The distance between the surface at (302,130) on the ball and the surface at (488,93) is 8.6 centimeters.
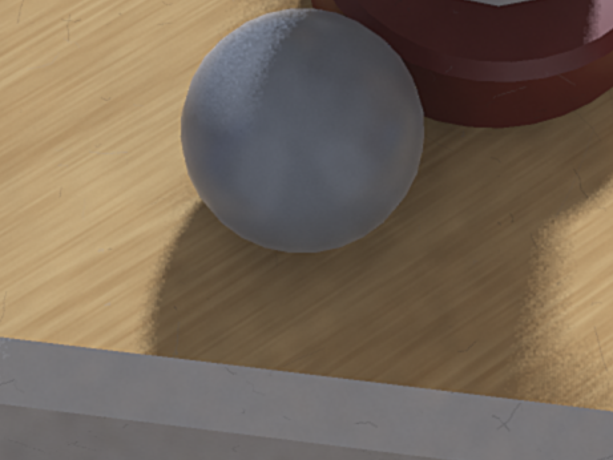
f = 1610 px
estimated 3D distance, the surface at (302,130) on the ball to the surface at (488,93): 8.6 centimeters
